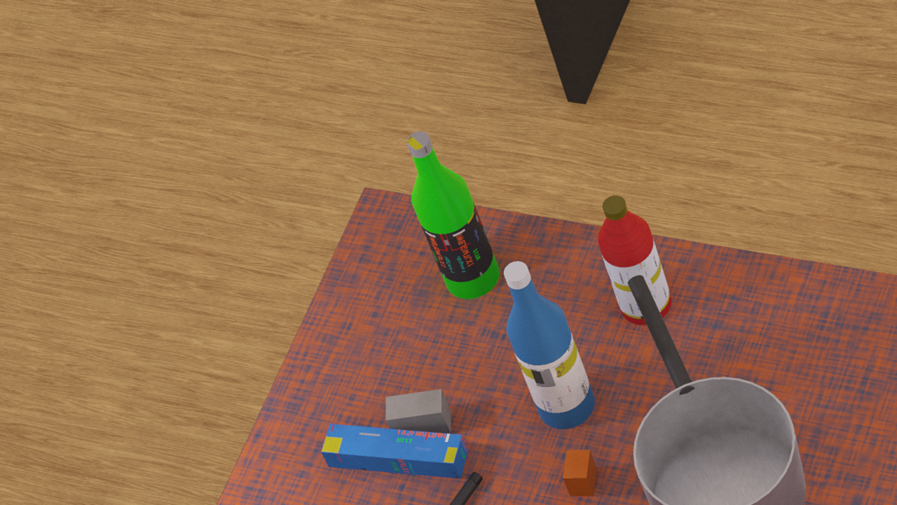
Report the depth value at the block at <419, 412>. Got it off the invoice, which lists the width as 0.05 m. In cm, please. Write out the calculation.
Real size = 5.0 cm, as given
Edges: (418, 392), (418, 431)
Size in the image = 431 - 392 = 39 px
Focal length ≈ 2840 px
Distance = focal length · real size / size in the image = 2840 · 5.0 / 39 = 364.1 cm
